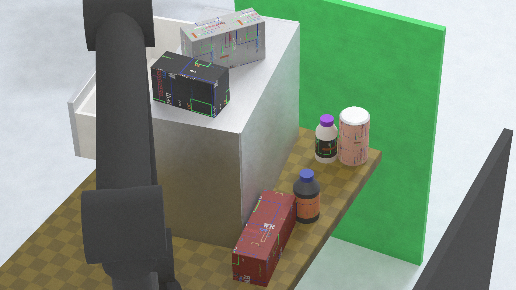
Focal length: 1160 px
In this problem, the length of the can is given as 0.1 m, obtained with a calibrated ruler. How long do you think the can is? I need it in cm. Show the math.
Physical size ≈ 10.0 cm, as given
No estimate is needed, so the answer is 10.0 cm.
